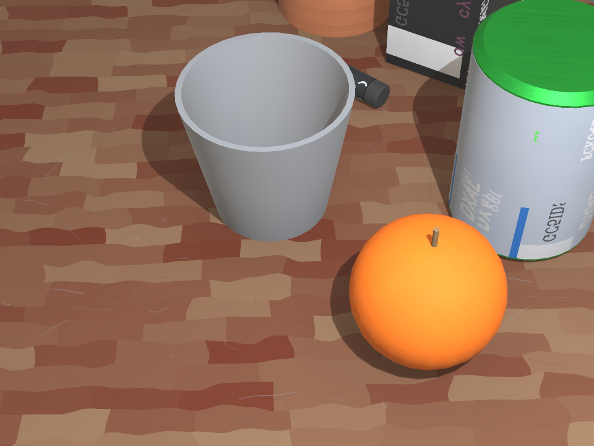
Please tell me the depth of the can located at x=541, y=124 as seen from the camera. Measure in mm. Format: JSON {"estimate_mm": 382}
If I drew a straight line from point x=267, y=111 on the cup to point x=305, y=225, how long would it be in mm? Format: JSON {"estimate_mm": 66}
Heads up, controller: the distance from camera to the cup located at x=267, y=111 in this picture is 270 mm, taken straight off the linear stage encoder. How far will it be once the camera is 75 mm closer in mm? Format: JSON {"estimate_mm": 195}
